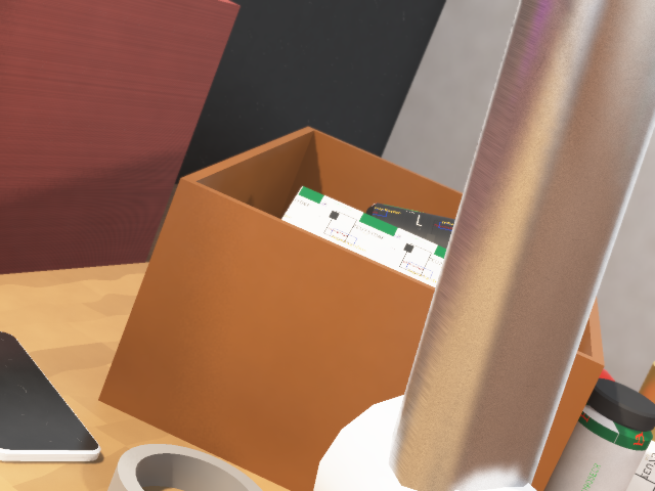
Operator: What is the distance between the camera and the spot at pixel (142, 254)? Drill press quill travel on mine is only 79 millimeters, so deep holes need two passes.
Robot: 1441 millimeters.
